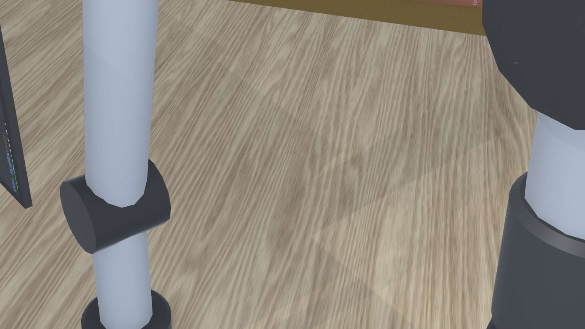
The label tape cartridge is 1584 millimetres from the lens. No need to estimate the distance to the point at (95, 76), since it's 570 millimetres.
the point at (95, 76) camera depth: 570 millimetres
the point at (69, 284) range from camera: 874 millimetres
